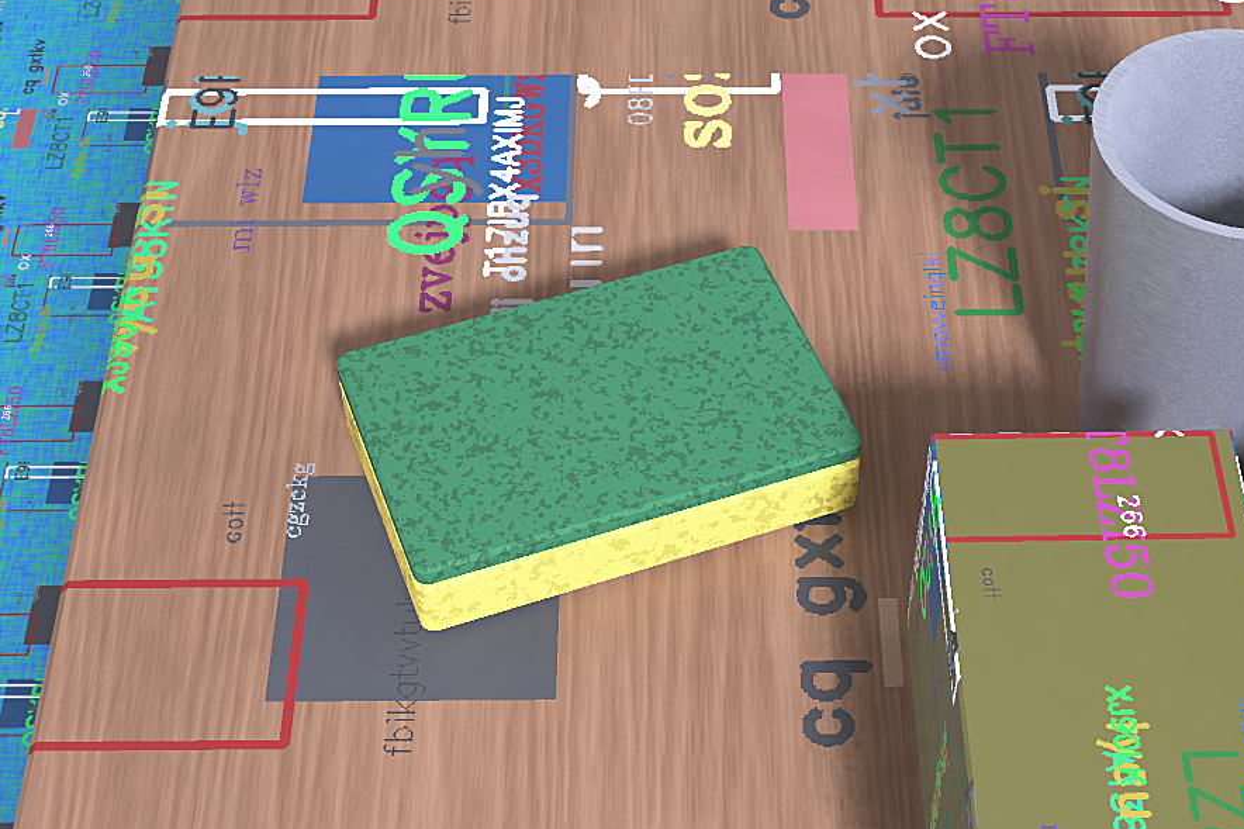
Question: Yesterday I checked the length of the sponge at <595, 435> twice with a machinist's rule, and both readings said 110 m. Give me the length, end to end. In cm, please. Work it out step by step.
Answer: 110 m can't be right, so I'll go by the picture.
Distance from the camera ≈ 53.7 cm
Endpoints: (374, 496), (821, 363)
Span in pixels = √((821 − 374)² + (496 − 363)²) = 466 px
Focal length ≈ 2290 px
Actual span = distance from the camera × span in pixels ÷ focal length = 53.7 × 466 ÷ 2290 = 10.9 cm
